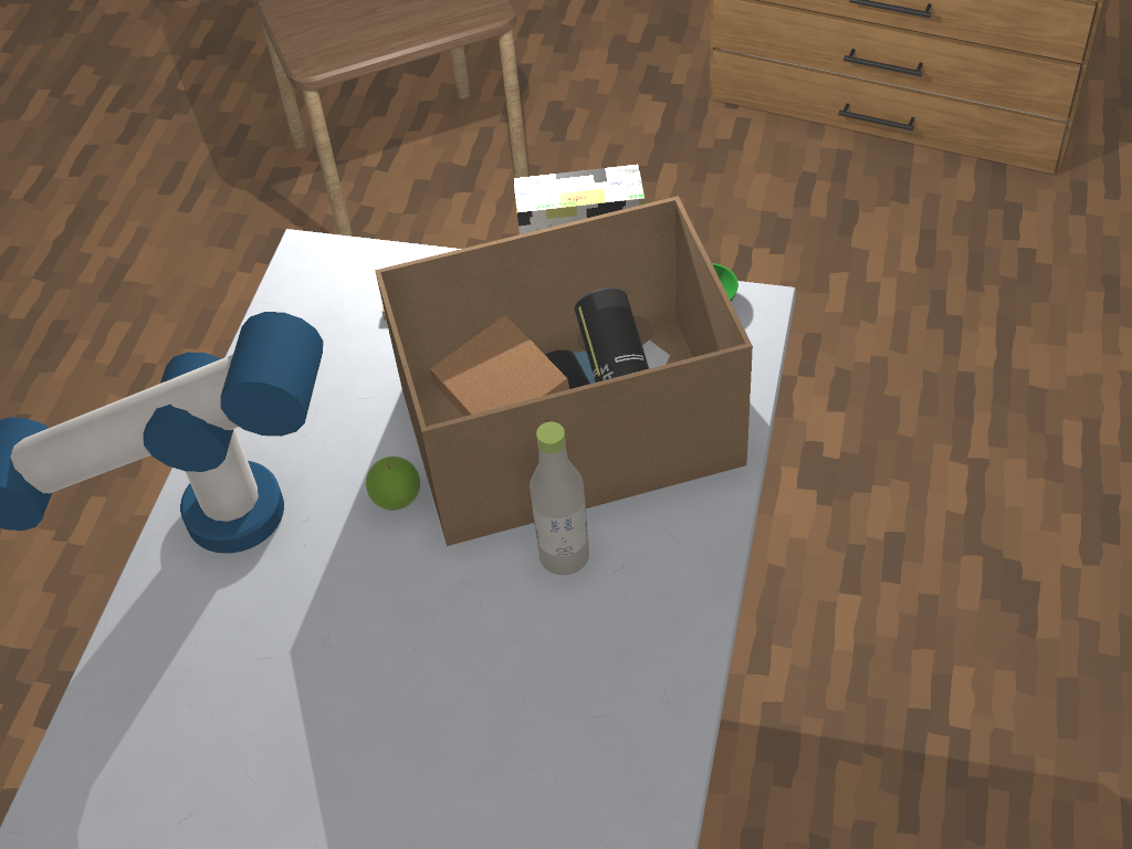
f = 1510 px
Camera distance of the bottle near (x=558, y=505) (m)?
1.67 m.
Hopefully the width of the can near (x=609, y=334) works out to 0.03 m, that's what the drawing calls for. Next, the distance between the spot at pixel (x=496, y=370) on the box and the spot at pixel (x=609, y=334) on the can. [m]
0.14 m.
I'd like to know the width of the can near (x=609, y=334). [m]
0.06 m.
